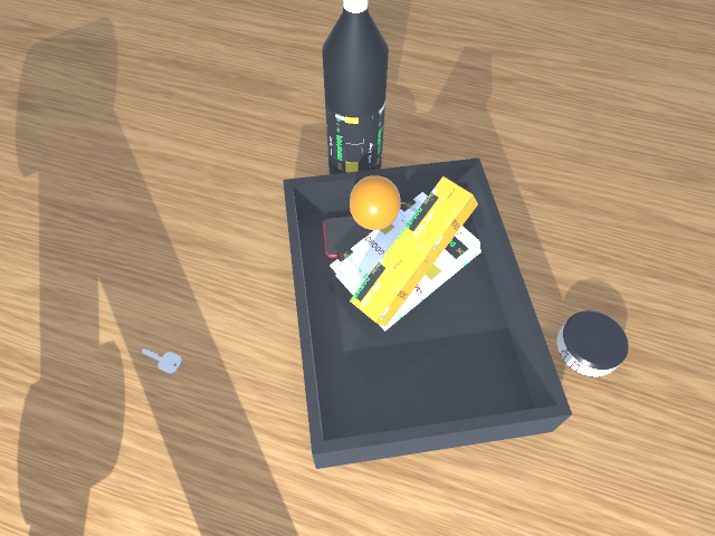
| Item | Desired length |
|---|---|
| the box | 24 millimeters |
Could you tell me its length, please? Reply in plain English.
About 197 millimeters, I think.

